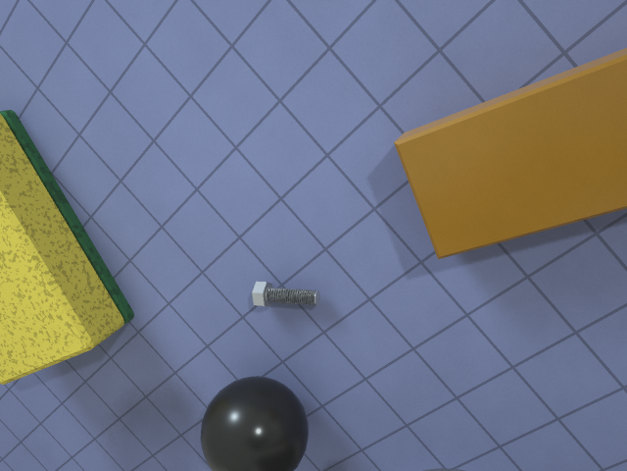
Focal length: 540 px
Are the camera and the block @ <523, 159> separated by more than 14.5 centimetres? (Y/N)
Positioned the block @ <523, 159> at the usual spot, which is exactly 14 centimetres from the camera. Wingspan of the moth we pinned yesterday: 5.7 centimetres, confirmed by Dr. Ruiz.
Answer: N
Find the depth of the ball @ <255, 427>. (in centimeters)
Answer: Approximately 18.2 centimetres
